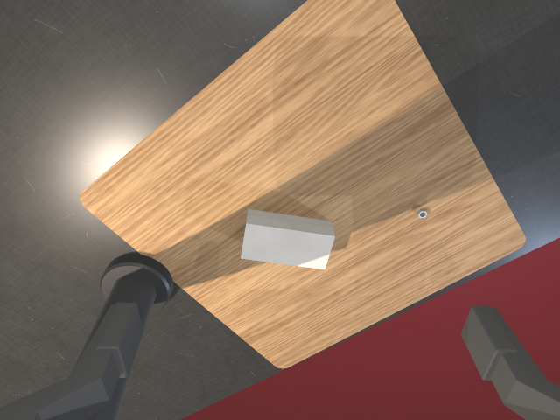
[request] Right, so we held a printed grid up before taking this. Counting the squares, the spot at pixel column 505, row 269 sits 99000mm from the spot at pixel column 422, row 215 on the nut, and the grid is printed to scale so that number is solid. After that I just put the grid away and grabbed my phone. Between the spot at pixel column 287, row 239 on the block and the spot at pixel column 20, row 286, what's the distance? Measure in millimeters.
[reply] 371mm
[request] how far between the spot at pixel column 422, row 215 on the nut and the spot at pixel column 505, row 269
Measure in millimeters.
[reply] I think there's been a mix-up: it looks like 1379mm, not 99000mm.
